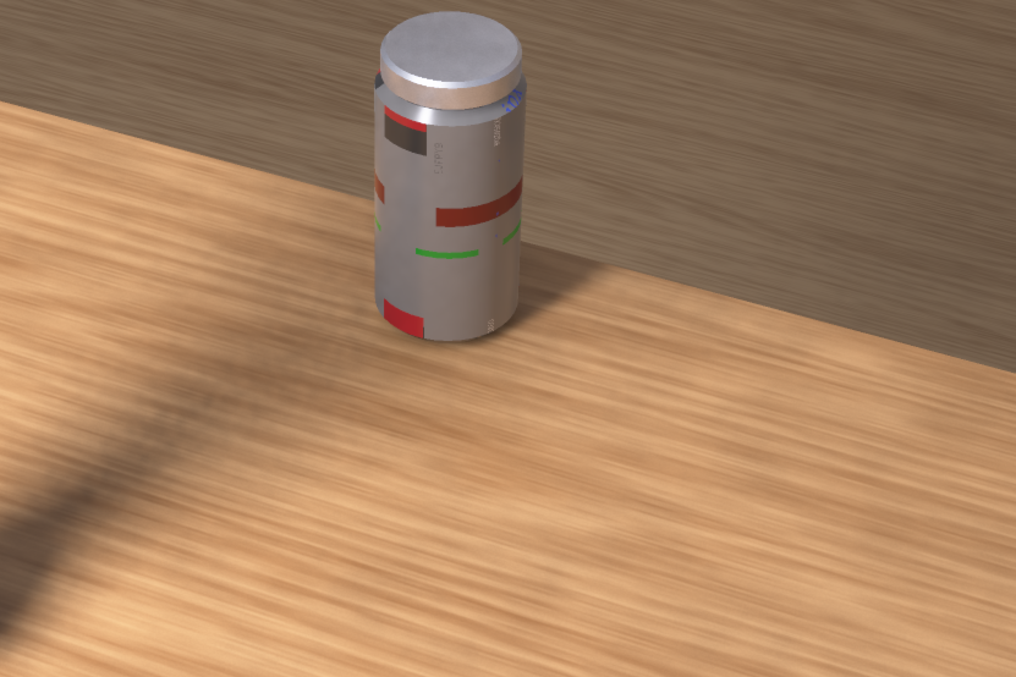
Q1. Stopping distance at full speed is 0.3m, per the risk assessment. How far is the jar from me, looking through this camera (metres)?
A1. 1.2m.

